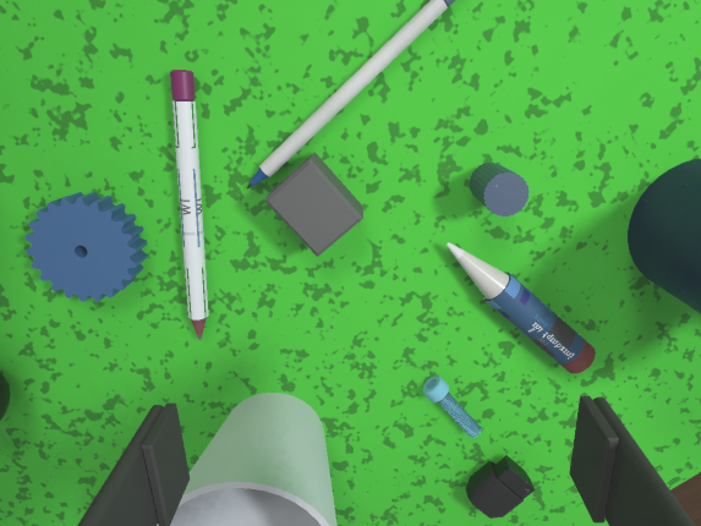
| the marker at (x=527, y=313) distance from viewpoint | 0.244 m |
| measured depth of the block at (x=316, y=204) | 0.218 m |
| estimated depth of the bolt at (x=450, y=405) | 0.271 m |
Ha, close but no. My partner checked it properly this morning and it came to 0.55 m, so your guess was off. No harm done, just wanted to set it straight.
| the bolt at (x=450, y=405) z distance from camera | 0.55 m |
